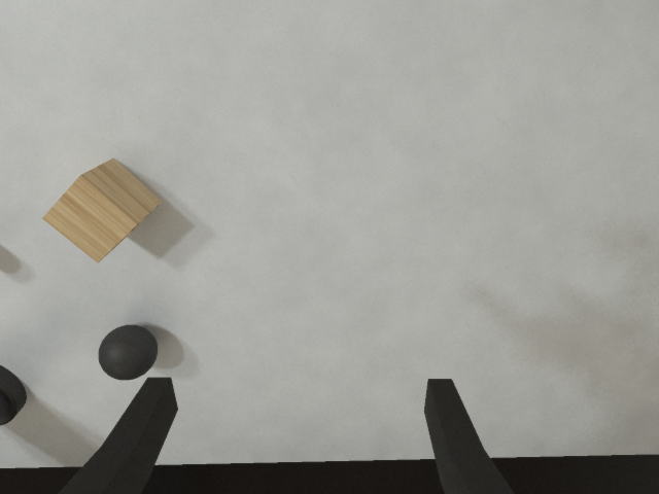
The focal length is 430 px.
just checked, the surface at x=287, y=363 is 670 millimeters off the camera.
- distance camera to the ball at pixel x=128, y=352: 582 millimeters.
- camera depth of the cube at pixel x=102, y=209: 482 millimeters.
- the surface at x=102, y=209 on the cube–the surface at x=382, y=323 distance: 397 millimeters.
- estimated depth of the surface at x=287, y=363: 670 millimeters.
